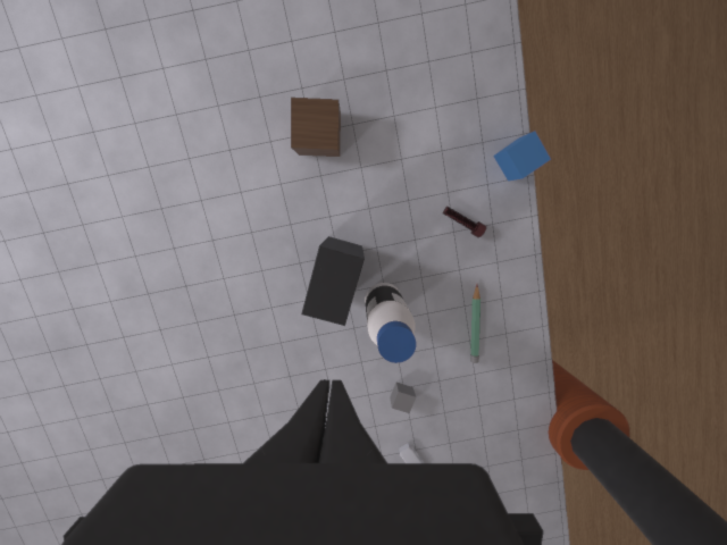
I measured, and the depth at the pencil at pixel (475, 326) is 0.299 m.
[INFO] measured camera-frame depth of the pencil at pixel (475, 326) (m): 0.299
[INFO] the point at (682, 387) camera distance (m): 1.134
